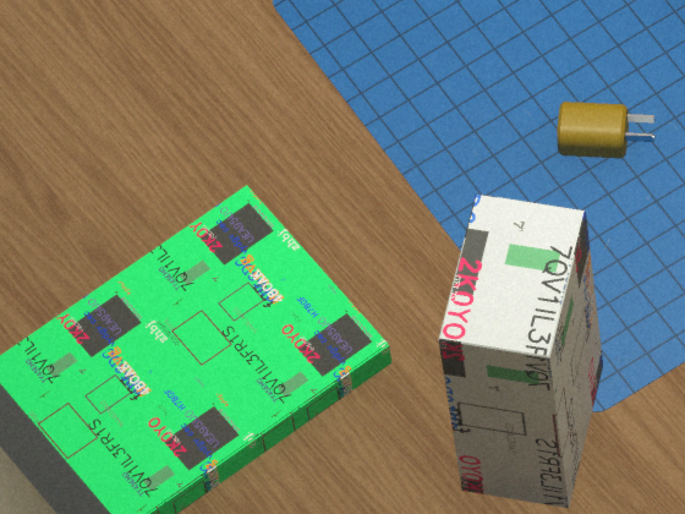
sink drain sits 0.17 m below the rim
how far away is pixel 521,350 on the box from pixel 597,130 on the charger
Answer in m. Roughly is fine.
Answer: 0.3 m.
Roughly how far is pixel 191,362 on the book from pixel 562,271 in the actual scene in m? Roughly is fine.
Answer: 0.3 m.
